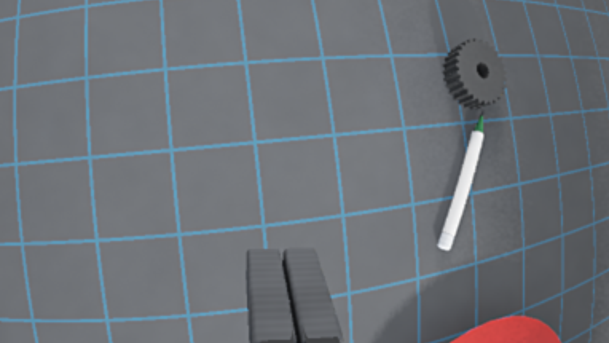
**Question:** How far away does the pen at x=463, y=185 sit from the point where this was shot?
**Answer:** 24 centimeters

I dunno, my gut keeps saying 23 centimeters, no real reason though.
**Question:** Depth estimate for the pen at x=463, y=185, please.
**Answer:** 24 centimeters

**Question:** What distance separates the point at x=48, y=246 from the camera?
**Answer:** 19 centimeters

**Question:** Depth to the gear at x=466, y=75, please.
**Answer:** 24 centimeters

